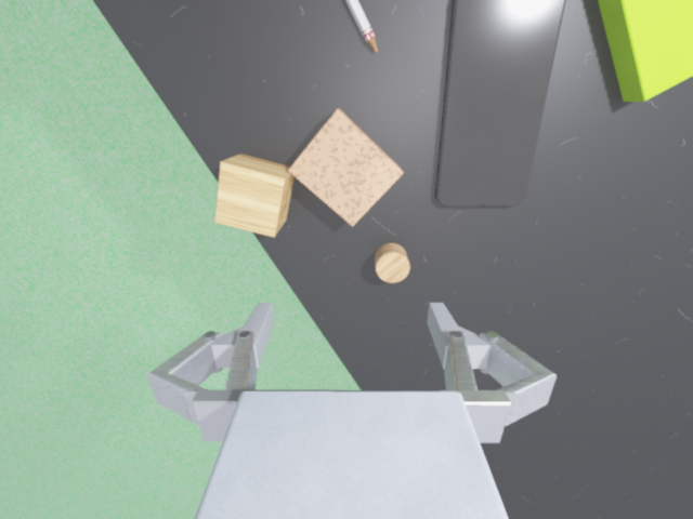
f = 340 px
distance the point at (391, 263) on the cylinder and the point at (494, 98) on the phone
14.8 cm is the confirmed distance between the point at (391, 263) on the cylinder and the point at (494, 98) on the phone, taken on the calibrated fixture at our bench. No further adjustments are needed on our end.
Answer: The answer is 14.8 cm.
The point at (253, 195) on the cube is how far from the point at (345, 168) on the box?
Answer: 7.2 cm
